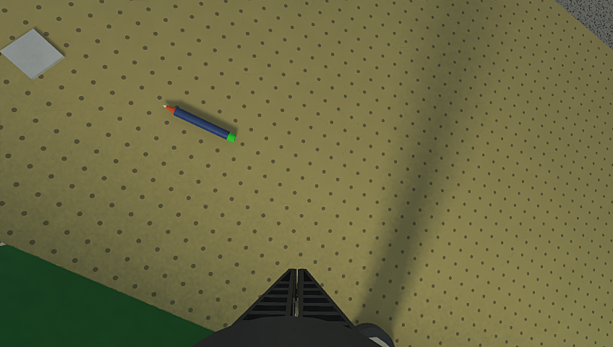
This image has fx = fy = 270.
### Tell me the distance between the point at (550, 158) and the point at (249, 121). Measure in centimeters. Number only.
61.8

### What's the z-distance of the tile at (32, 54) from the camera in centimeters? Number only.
35.4

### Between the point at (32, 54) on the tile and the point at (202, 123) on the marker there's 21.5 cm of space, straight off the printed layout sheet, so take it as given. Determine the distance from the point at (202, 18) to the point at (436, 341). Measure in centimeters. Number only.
62

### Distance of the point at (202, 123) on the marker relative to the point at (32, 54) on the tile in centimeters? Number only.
21.5

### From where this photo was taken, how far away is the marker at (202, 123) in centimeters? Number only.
37.1

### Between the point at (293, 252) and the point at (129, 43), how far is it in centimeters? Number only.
36.9

